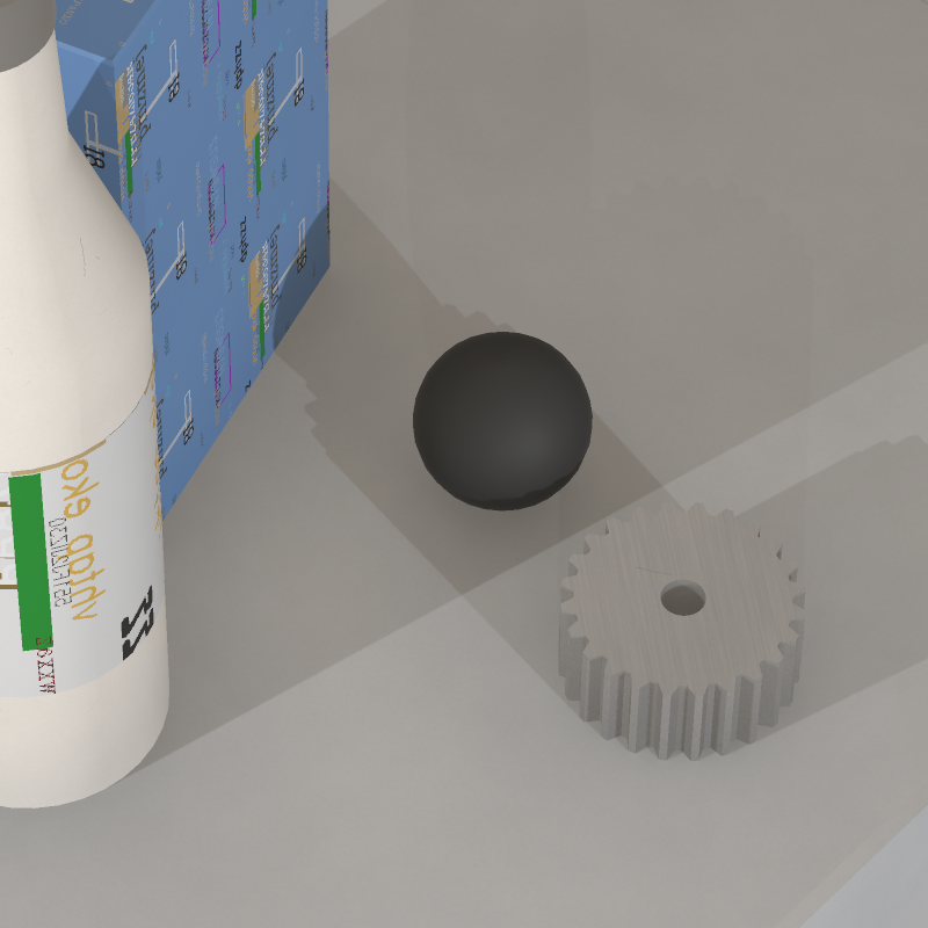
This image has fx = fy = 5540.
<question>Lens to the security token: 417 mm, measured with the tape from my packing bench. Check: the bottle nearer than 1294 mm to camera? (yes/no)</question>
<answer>Yes</answer>
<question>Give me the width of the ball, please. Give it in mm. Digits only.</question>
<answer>39</answer>
